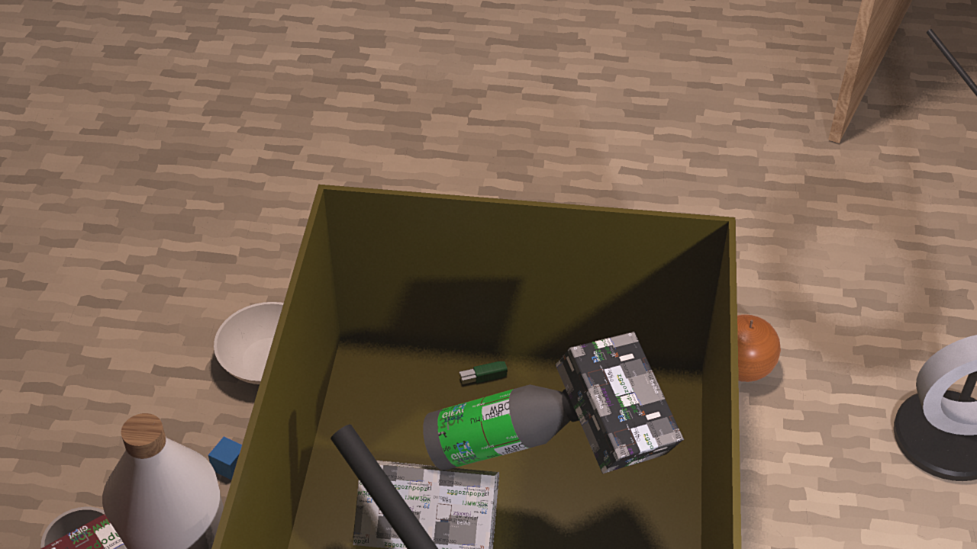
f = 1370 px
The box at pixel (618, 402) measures 7.4 cm across.
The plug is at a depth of 142.2 cm.
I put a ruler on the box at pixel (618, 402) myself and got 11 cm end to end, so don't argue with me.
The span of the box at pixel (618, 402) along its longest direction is 11 cm.
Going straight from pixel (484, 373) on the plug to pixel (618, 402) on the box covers 29.2 cm.
